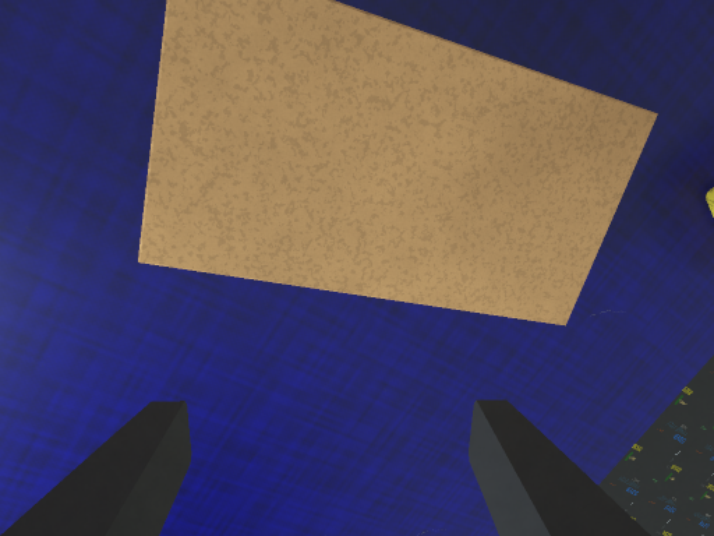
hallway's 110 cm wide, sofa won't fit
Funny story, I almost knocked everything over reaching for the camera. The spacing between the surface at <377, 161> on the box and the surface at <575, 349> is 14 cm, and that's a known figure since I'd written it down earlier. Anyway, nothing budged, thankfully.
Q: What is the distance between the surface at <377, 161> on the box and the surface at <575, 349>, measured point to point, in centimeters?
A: 14
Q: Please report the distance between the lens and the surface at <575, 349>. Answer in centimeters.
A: 19.8
